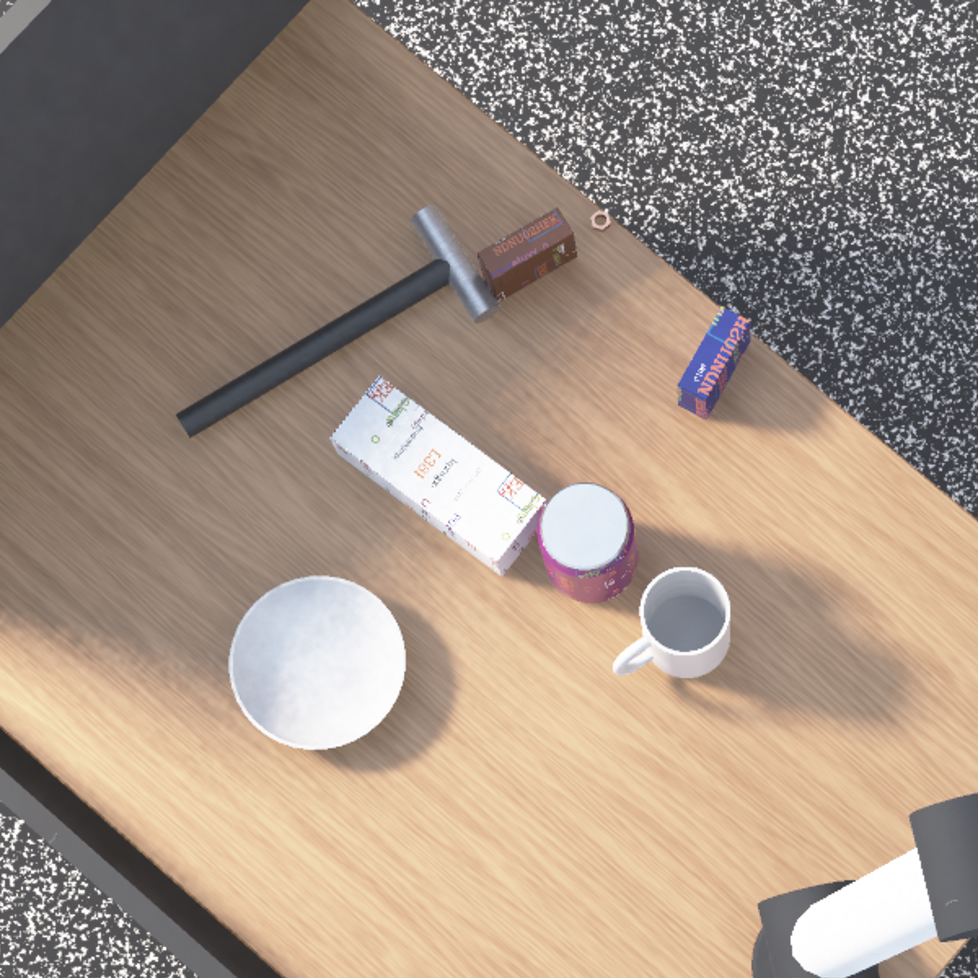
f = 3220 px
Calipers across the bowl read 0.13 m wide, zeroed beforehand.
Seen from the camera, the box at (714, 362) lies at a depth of 2.42 m.
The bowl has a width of 0.13 m.
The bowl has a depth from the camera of 2.43 m.
